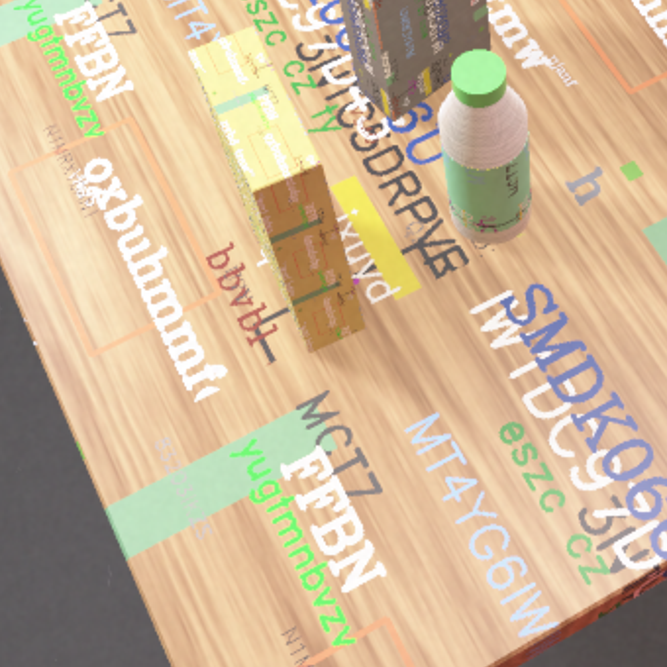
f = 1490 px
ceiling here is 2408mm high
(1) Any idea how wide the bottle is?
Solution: ~49mm
